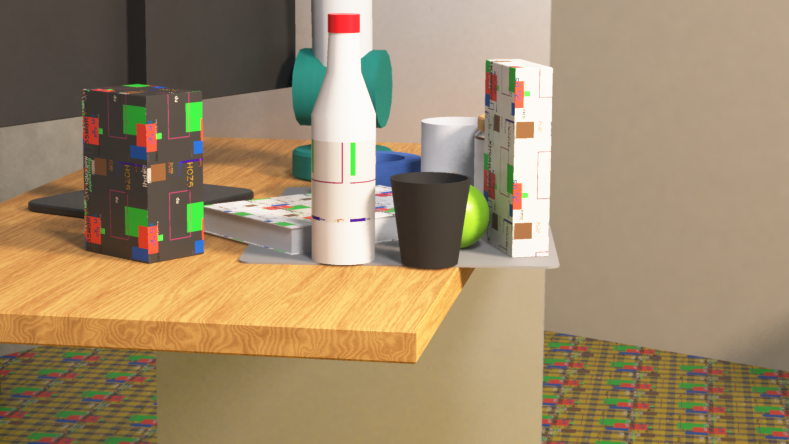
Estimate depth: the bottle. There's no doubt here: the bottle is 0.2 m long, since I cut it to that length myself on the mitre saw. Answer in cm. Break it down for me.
Actual span ≈ 20.0 cm (your figure)
Opposite edges: (343, 13), (343, 264)
Span in pixels = 264 - 13 = 251 px
Focal length ≈ 1780 px
Depth = focal length · actual span / span in pixels = 1780 · 20.0 / 251 = 141.8 cm
